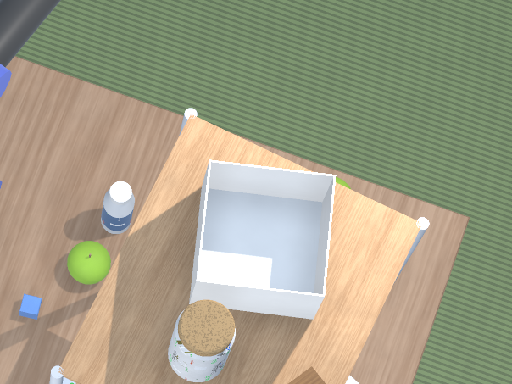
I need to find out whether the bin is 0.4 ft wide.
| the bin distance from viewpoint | 8.4 ft. |
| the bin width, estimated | 0.5 ft. |
